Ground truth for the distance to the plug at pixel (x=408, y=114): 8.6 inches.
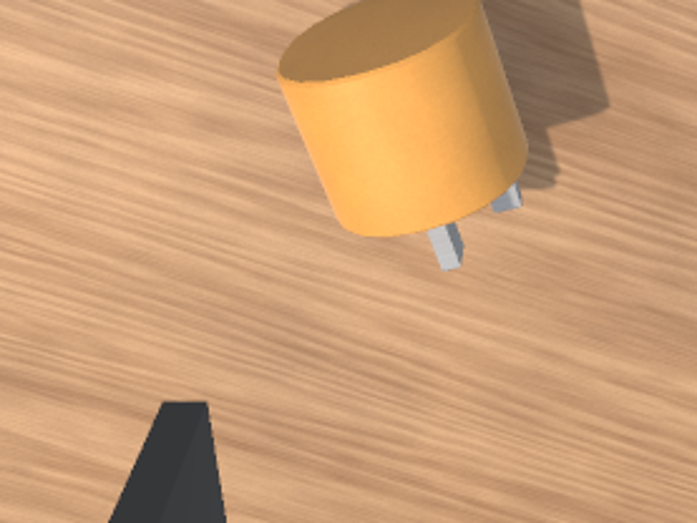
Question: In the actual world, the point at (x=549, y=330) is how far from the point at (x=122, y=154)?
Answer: about 4.3 inches

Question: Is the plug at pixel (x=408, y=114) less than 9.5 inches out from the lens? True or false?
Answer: true

